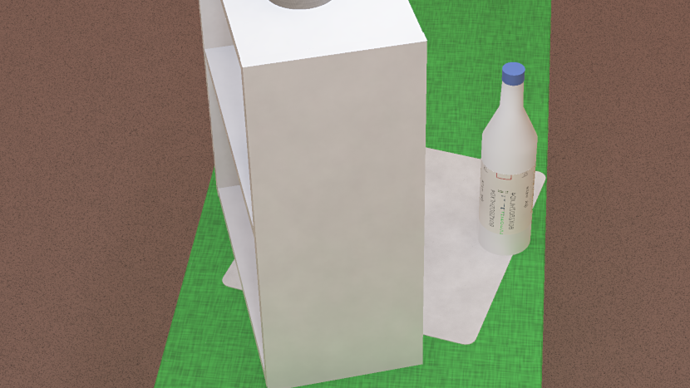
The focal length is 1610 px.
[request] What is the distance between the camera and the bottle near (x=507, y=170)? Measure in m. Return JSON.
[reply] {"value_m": 2.2}
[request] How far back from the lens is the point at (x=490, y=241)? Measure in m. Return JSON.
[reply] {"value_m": 2.29}
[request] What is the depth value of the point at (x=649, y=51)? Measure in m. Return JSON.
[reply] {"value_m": 3.87}
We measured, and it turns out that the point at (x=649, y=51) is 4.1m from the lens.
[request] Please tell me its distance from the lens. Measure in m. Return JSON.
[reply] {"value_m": 4.1}
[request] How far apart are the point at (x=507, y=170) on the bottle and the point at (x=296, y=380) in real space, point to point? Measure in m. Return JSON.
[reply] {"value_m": 0.43}
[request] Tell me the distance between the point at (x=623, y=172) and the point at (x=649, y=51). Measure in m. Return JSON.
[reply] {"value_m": 0.5}
